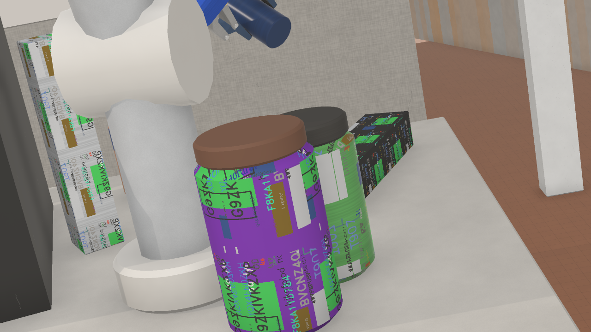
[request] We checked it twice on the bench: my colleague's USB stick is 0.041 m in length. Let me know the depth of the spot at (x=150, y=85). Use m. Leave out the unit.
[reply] 0.635
